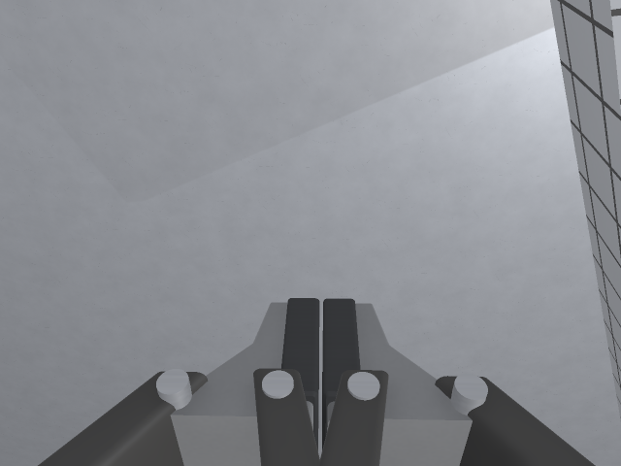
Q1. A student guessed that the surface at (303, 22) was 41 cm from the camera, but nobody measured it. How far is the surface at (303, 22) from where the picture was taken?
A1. 86.7 cm

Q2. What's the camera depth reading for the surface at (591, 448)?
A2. 171.5 cm

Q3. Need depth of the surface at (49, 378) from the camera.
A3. 164.2 cm

